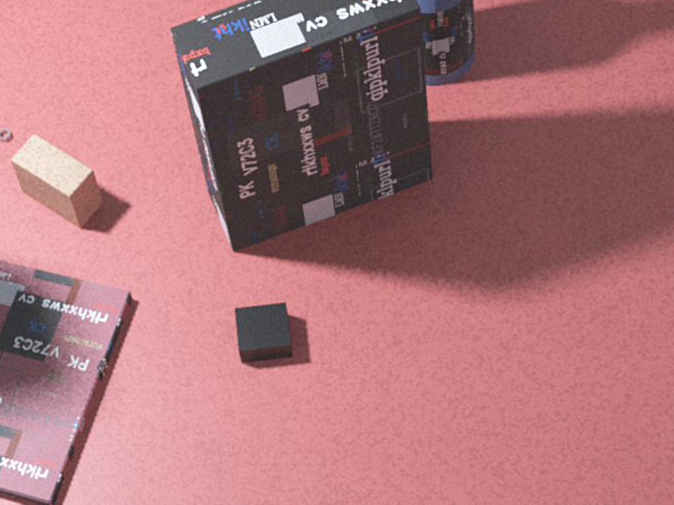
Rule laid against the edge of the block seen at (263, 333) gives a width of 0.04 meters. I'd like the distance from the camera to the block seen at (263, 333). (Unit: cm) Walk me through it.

Physical size: about 4.0 cm (given)
Endpoints: (236, 335), (289, 329)
Size in the image = sqrt((289 - 236)^2 + (335 - 329)^2) = 53 px
Focal length: about 2210 px
Depth = focal length * physical size / size in the image = 2210 * 4.0 / 53 = 166.8 cm
